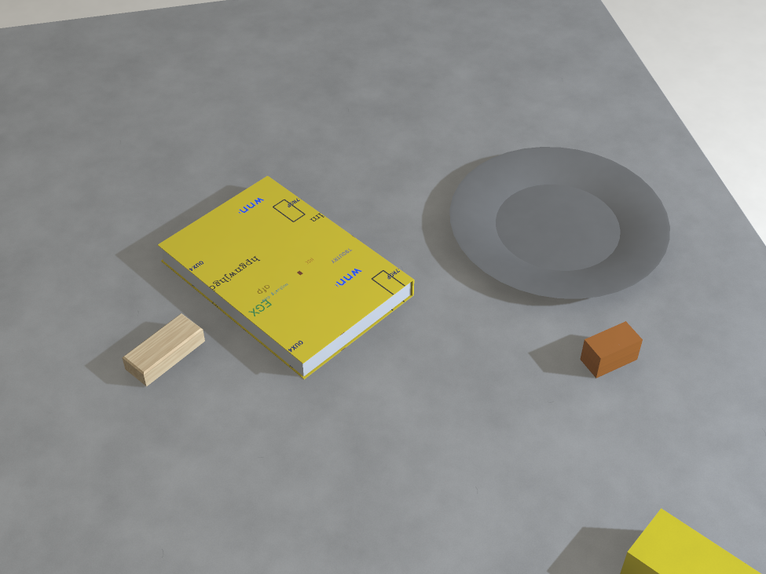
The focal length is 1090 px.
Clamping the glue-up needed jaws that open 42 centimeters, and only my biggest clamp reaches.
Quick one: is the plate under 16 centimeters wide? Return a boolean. False
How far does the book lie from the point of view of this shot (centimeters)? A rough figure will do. 97 centimeters
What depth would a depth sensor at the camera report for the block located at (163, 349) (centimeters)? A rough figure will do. 92 centimeters
